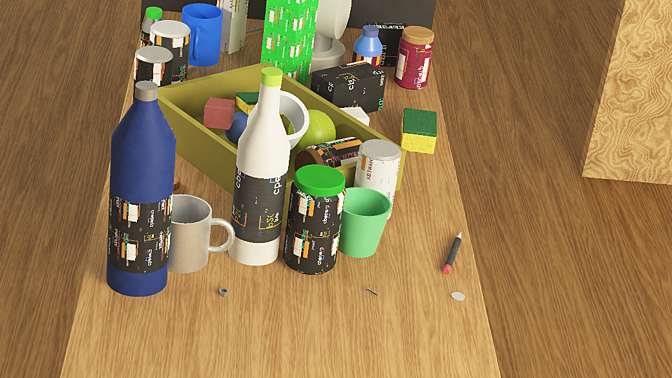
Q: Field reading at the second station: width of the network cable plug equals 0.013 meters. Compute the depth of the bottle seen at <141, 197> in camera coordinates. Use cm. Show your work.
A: Actual size ≈ 8.6 cm
Edges: (109, 187), (172, 190)
Size in pixels = sqrt((172 - 109)^2 + (190 - 187)^2) = 63 px
Focal length ≈ 1330 px
Depth = focal length * actual size / size in pixels = 1330 * 8.6 / 63 = 181.6 cm
